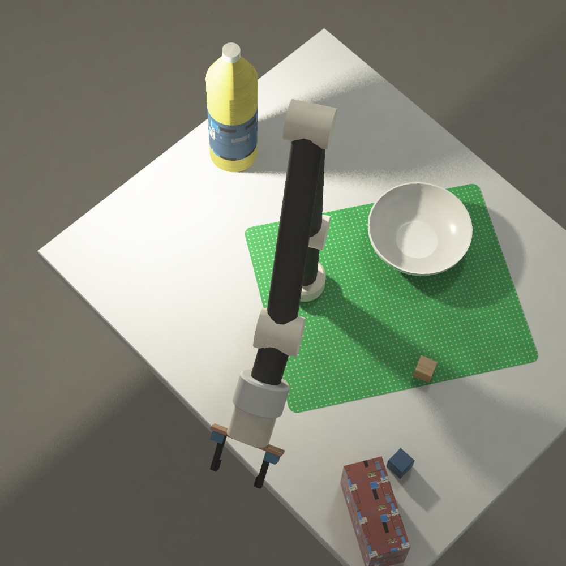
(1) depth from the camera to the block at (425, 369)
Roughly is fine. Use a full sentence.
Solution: In camera coordinates, the block at (425, 369) has a depth of 2.2 m.
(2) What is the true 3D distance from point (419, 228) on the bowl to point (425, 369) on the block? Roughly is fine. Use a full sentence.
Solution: The straight-line distance between point (419, 228) on the bowl and point (425, 369) on the block is 0.3 m.
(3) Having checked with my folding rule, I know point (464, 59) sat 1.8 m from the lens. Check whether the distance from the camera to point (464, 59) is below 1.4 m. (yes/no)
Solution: No
